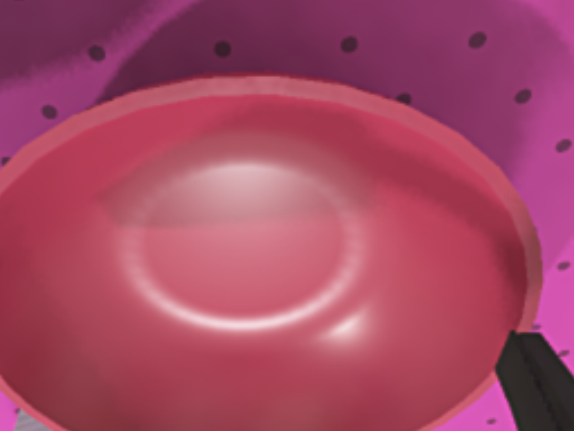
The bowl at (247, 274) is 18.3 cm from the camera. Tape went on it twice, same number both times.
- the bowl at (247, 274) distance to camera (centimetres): 18.3
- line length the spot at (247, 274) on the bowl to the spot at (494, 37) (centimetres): 9.2
